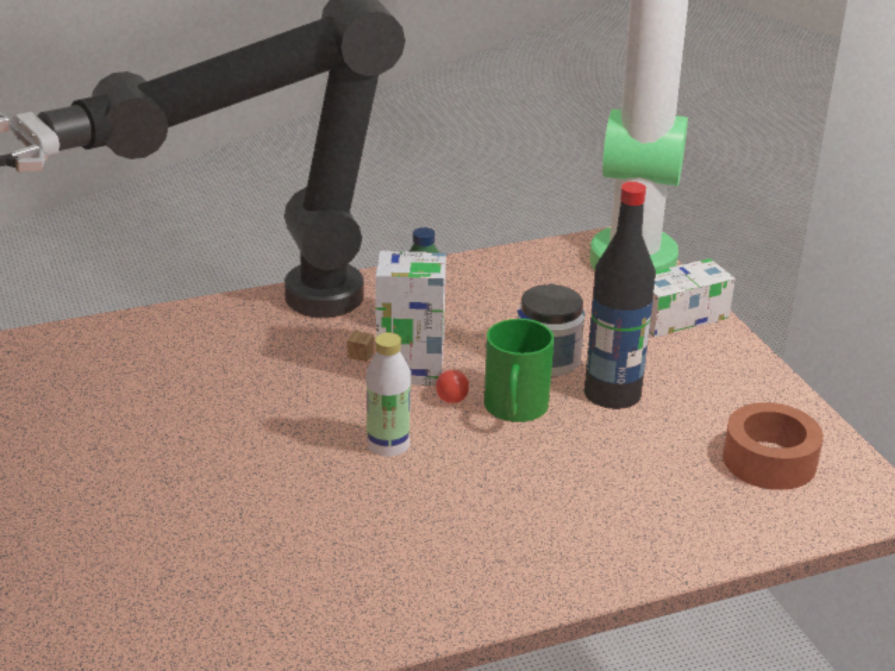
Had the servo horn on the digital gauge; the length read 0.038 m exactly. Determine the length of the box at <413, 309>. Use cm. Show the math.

Distance: about 186.7 cm
Endpoints: (411, 252), (411, 383)
Size in pixels = 383 - 252 = 131 px
Focal length: about 1440 px
True size = distance * size in pixels / focal length = 186.7 * 131 / 1440 = 17.0 cm
